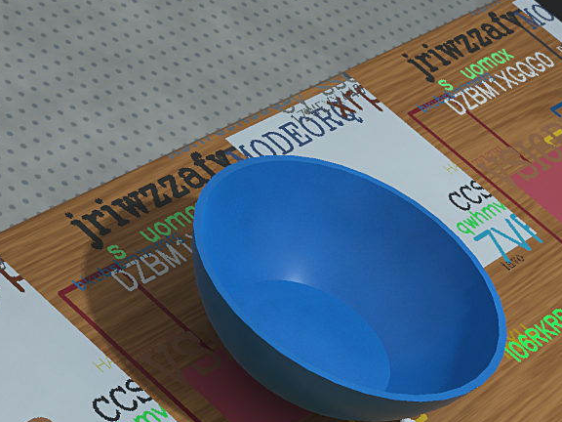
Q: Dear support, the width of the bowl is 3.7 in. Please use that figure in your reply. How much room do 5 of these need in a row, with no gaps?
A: It works out to 18.5 in.
